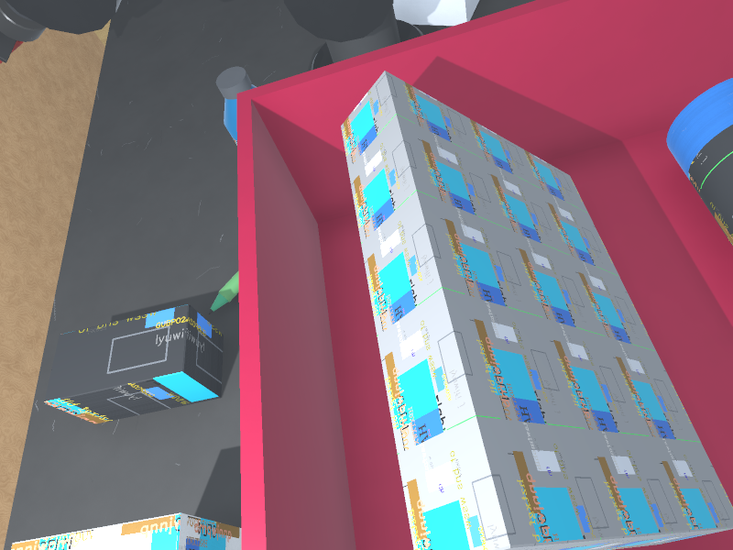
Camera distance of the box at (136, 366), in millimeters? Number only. 435
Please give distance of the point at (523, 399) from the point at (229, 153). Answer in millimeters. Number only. 513
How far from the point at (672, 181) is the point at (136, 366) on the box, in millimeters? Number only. 497
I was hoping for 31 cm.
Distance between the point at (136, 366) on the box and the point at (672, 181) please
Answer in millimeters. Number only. 497
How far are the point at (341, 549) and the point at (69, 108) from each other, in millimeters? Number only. 827
